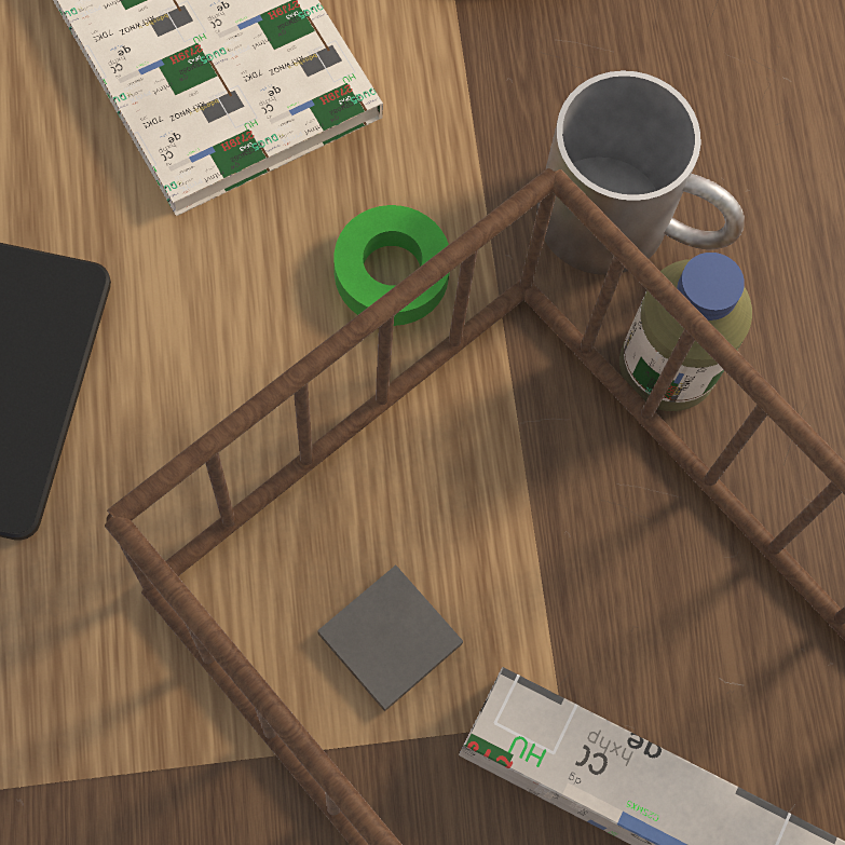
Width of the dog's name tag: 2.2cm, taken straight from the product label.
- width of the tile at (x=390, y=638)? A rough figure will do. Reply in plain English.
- Probably around 5cm.
